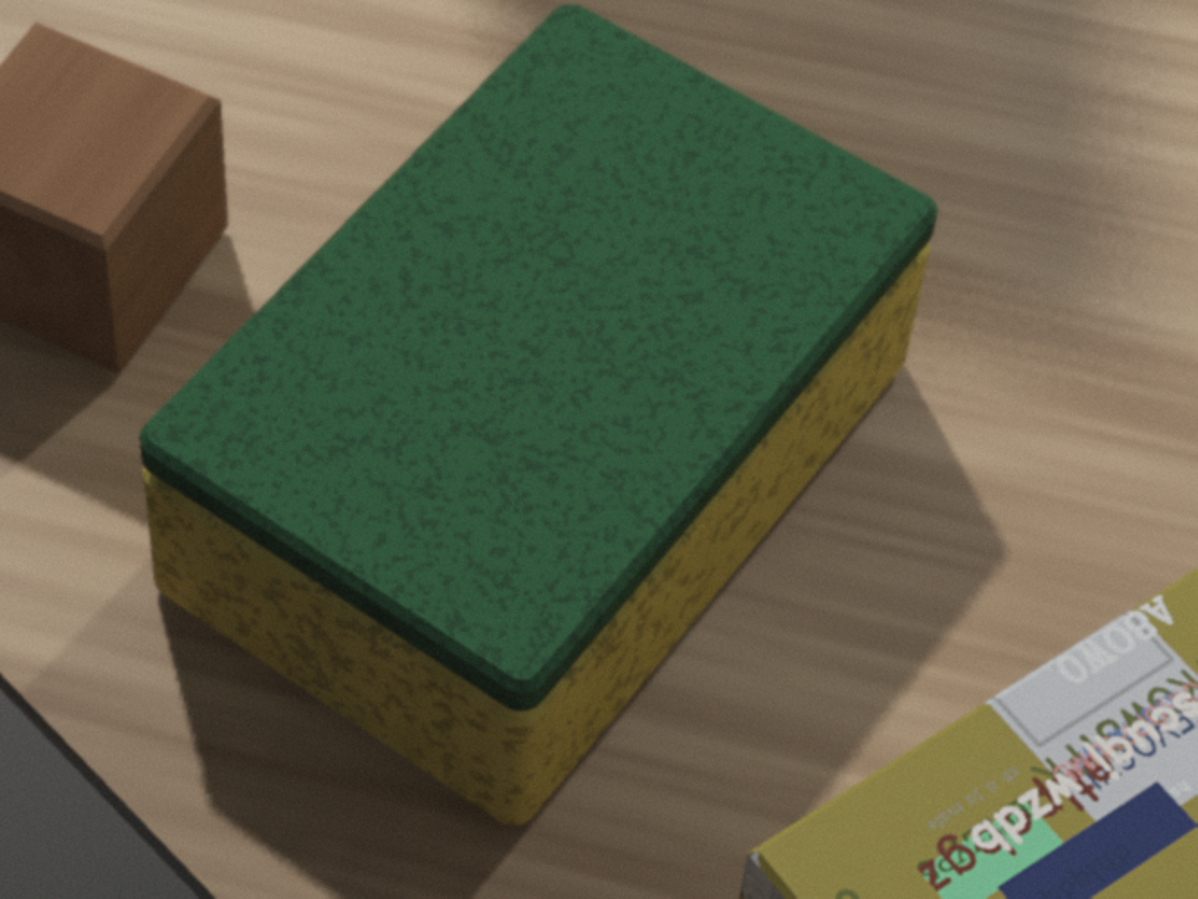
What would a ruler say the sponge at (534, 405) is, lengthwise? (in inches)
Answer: 3.6 inches.
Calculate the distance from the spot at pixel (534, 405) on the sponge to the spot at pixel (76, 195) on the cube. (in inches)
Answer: 2.6 inches.
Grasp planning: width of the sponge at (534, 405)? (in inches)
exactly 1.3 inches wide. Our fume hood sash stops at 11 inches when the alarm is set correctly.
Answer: 1.3 inches.
